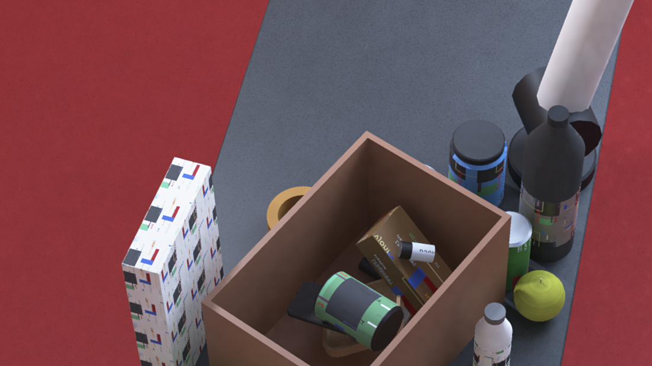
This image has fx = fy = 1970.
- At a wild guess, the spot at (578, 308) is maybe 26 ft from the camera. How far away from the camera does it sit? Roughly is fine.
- It's 13 ft away.
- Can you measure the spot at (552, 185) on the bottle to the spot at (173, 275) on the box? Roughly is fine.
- Just about 2 ft.
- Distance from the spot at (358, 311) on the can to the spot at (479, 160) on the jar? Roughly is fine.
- Straight line: 1 ft.
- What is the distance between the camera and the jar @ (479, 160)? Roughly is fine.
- 10 ft, roughly.
